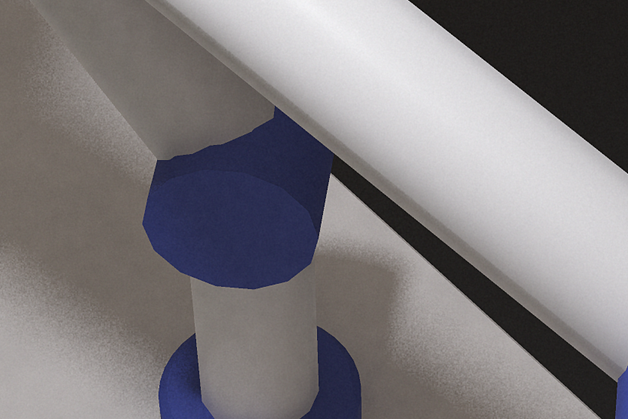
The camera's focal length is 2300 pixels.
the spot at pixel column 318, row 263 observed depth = 113.1cm
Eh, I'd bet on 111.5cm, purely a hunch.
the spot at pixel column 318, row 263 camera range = 113.1cm
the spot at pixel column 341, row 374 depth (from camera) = 103.9cm
